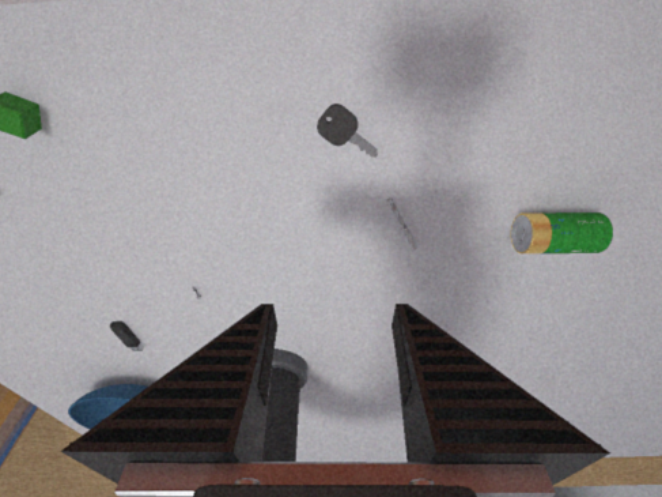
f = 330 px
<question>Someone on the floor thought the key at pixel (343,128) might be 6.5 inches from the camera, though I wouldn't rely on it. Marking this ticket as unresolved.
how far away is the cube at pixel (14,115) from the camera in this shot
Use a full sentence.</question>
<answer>Relative to the camera, the cube at pixel (14,115) sits at a depth of 7.9 inches.</answer>
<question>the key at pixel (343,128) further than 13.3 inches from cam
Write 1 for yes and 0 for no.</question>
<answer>0</answer>
